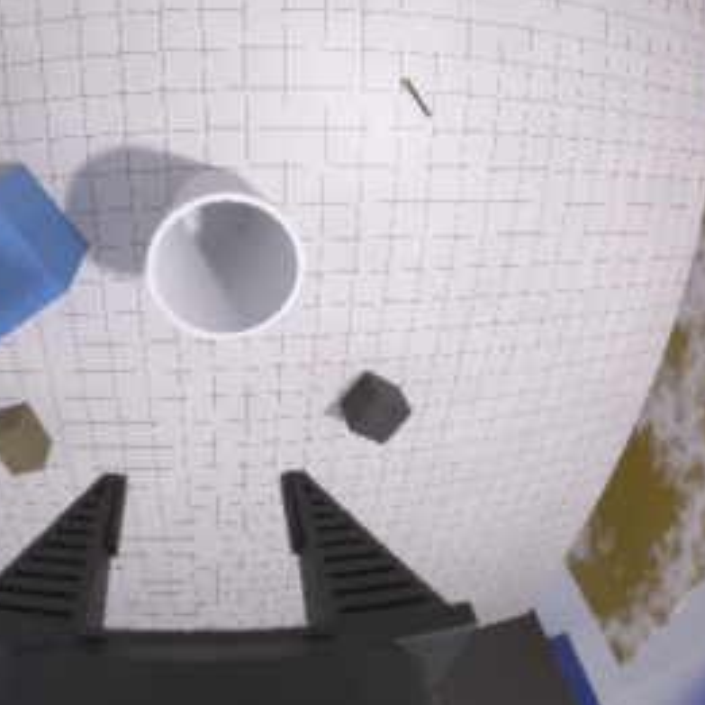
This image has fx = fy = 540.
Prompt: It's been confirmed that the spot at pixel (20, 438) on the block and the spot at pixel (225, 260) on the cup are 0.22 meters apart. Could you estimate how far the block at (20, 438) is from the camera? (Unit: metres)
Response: 0.364 meters.

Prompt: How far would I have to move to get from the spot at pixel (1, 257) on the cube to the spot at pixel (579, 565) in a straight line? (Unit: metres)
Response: 1.004 meters.

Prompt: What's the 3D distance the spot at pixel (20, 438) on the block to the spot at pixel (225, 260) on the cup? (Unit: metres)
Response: 0.22 meters.

